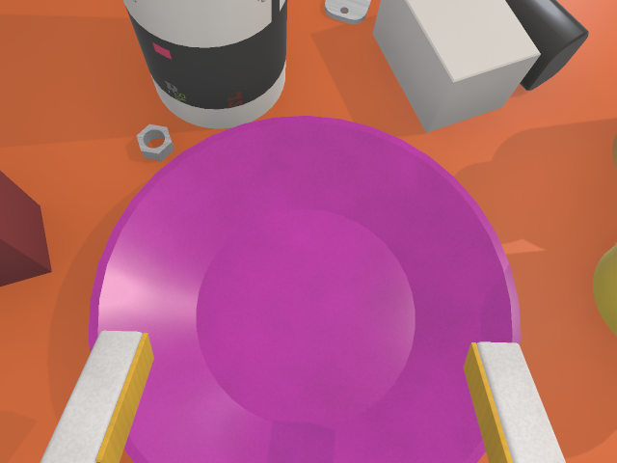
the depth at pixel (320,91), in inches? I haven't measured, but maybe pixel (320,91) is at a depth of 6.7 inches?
9.1
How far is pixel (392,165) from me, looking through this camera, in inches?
7.8
